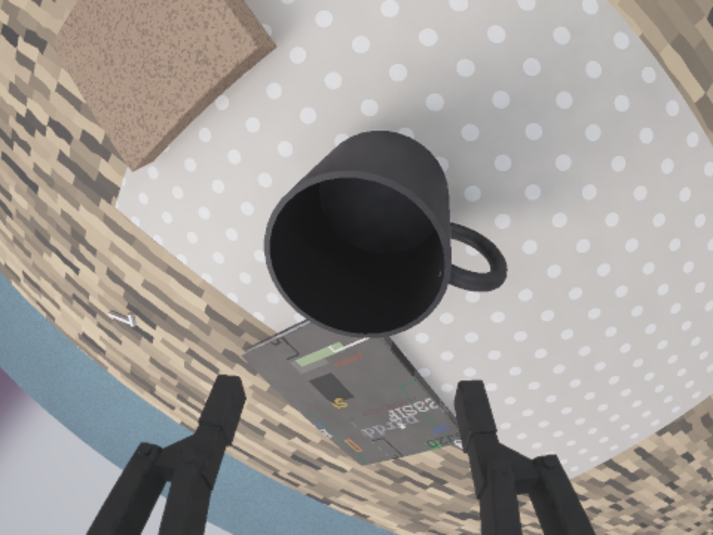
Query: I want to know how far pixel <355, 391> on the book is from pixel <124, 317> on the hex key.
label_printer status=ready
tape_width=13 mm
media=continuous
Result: Approx. 266 mm
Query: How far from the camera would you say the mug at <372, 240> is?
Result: Approx. 268 mm
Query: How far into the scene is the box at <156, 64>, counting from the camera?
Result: Approx. 204 mm
